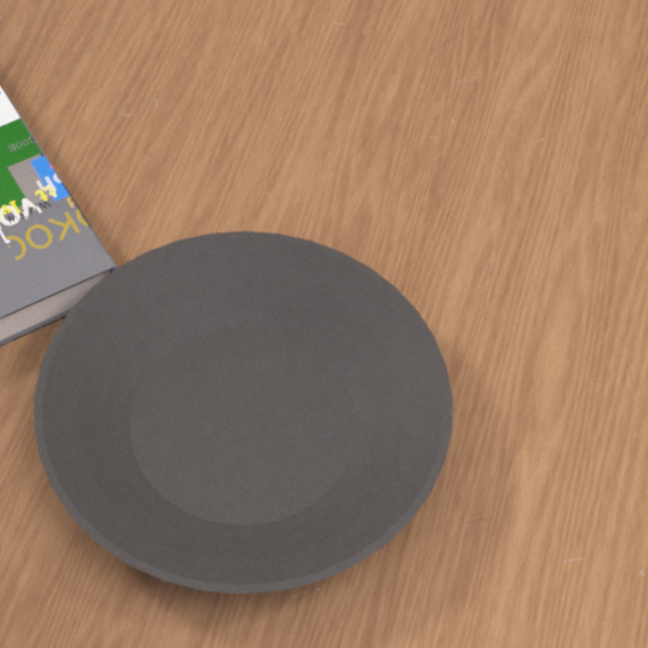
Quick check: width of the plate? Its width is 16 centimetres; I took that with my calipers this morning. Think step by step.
Actual size ≈ 16.0 cm (from the question)
So the width is 16.0 cm.
